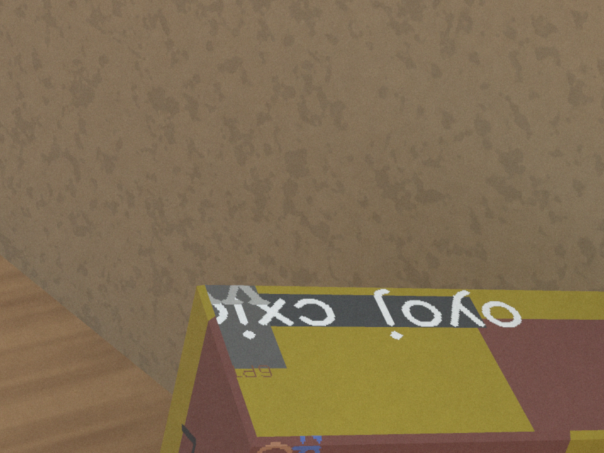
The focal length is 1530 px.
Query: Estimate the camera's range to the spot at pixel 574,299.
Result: Around 21.5 centimetres.
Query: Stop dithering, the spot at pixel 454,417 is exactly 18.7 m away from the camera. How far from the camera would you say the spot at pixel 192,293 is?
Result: Around 30.9 centimetres.
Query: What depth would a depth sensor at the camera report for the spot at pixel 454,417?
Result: That 18.7 m doesn't fit this picture. I'd estimate 18.7 centimetres.
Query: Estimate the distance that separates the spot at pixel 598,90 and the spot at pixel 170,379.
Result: Around 12.7 centimetres.
